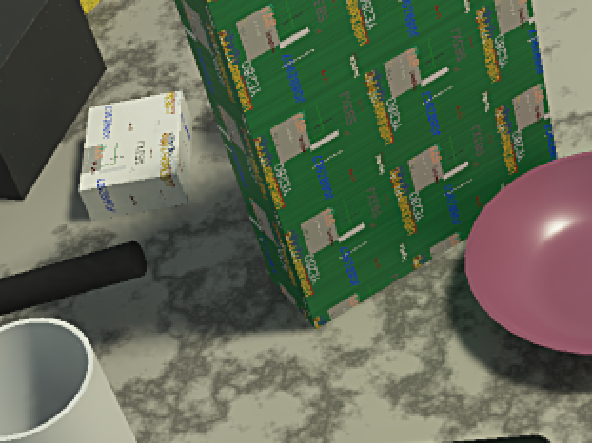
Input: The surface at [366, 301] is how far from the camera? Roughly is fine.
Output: 0.99 m
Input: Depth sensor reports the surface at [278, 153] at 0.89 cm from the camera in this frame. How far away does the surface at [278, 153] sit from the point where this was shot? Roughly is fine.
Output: About 0.89 m, going by the photo. Is 0.89 cm a typo?
